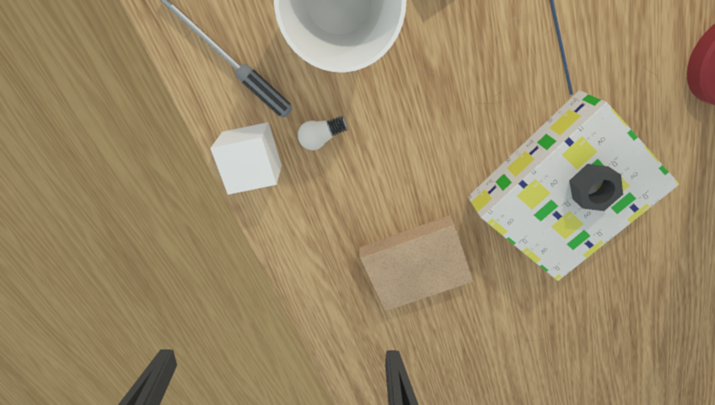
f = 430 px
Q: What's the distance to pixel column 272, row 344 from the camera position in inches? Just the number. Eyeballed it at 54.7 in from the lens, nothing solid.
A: 64.9
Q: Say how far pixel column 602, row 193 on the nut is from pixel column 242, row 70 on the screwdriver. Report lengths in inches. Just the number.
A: 14.1
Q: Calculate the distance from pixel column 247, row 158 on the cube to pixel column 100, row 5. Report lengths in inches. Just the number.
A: 39.6
